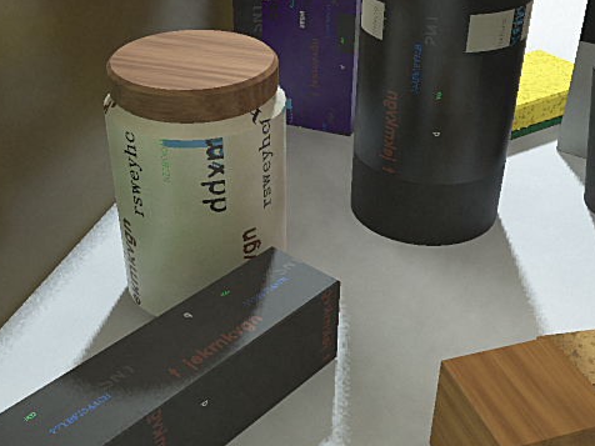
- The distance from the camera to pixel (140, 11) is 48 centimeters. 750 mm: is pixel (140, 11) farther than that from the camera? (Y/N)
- N
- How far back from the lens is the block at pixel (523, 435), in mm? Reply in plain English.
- 270 mm.
